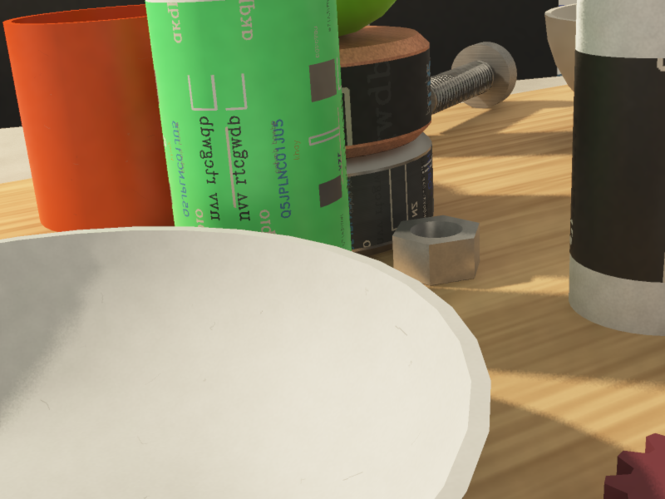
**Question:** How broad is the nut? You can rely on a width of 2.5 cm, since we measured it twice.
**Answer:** 2.5 cm

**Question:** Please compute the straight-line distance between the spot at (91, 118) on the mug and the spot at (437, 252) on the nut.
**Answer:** around 13.4 cm

